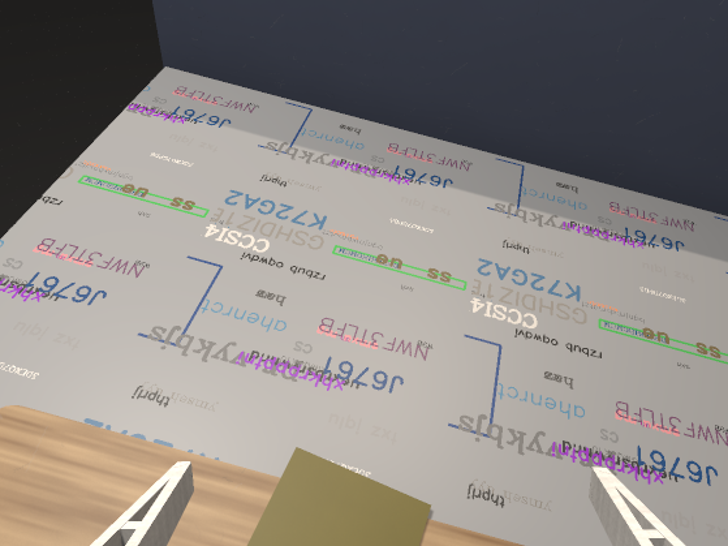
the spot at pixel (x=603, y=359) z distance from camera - 0.399 m
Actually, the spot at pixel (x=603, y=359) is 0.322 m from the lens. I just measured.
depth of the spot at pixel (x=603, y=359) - 0.322 m
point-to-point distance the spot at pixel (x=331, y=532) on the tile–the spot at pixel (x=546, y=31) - 0.322 m
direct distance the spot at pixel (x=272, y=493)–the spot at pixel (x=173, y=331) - 0.102 m
